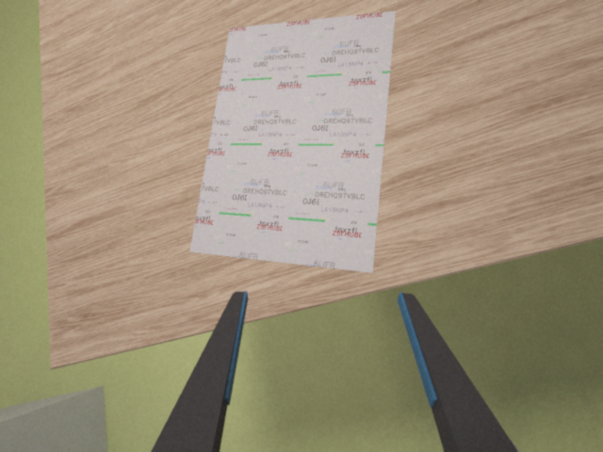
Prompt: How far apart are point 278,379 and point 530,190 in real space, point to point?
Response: 112.3 cm

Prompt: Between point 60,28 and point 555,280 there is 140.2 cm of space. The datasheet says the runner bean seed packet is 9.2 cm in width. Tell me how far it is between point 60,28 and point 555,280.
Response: I get 140.2 cm.

